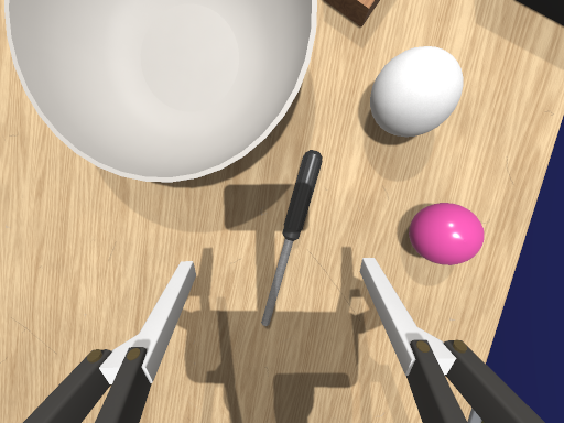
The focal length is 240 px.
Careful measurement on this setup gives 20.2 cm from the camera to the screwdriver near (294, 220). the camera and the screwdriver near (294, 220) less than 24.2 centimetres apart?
yes
